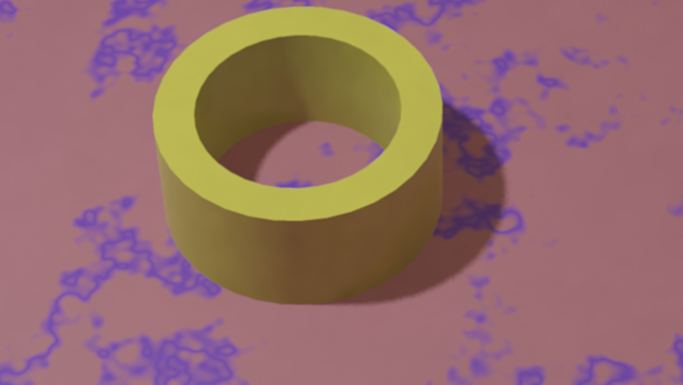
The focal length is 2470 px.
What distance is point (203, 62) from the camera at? 92.2 cm
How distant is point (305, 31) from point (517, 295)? 12.8 cm
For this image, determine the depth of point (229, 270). 90.3 cm
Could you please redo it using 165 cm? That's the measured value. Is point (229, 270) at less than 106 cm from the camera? no
